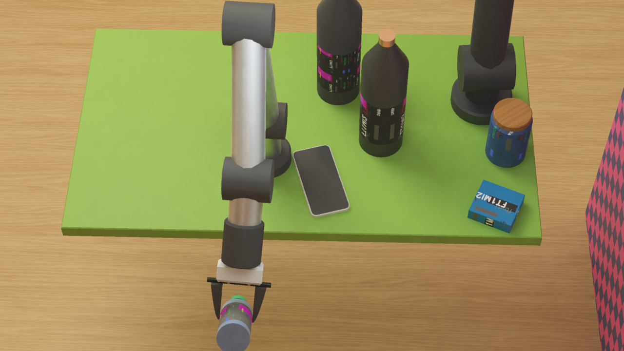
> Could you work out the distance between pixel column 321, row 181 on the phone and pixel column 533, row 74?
roughly 1.25 m
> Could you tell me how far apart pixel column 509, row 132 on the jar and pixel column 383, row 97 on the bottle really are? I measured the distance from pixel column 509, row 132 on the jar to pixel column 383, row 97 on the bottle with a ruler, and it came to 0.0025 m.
Roughly 0.25 m. The 0.0025 m figure must have the wrong number or unit.
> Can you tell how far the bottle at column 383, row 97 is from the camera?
2.31 m or so.
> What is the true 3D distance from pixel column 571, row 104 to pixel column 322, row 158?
Approximately 1.2 m.
